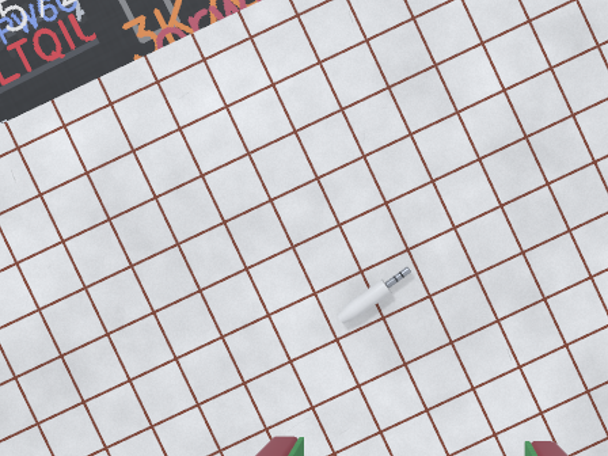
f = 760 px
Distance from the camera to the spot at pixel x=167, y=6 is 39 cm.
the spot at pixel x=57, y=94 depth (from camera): 39.7 cm
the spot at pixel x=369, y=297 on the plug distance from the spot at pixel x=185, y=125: 12.4 cm
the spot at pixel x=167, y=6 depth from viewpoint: 39 cm
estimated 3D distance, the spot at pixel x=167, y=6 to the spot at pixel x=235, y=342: 16.9 cm
